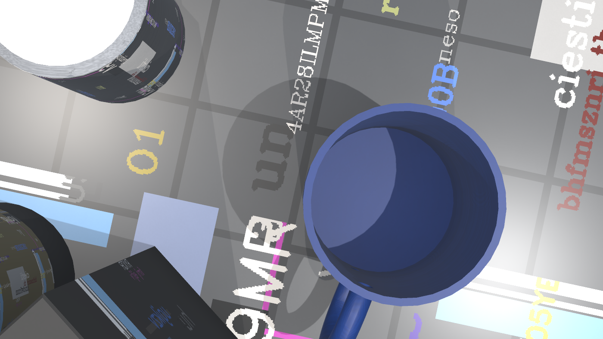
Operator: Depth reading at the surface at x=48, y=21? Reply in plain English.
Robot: Depth: 14.1 inches.
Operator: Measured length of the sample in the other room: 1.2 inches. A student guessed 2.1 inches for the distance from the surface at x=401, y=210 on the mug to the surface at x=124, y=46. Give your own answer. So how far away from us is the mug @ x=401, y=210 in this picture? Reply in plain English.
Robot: That's 18.7 inches.
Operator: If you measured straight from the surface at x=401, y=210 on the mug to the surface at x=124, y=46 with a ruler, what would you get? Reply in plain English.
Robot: I'd say 6.9 inches.
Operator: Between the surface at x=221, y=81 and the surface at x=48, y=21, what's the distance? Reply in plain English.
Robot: ~5.3 inches
